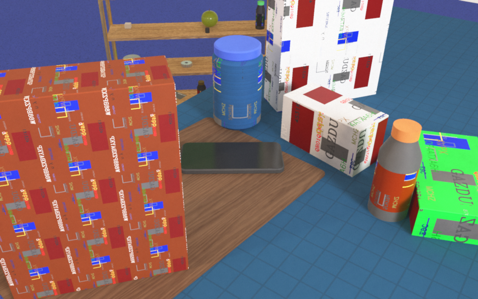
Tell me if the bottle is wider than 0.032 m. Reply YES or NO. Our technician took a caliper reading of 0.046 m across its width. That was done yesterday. YES
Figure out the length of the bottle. 0.126 m
